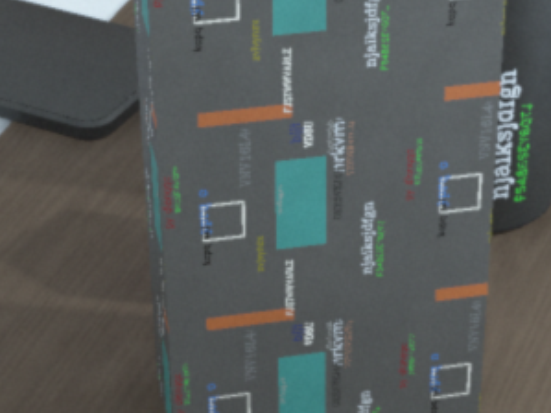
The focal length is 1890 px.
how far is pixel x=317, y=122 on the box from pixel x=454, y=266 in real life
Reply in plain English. Approximately 2.5 inches.
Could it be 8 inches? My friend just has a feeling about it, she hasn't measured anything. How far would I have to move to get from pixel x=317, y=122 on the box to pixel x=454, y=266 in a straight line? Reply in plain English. It comes to 2.5 inches.
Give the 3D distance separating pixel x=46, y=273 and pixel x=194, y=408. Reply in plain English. That's roughly 4.2 inches.
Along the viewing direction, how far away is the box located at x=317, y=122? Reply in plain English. Roughly 19.1 inches.
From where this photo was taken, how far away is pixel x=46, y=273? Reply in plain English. Estimated at 24.2 inches.
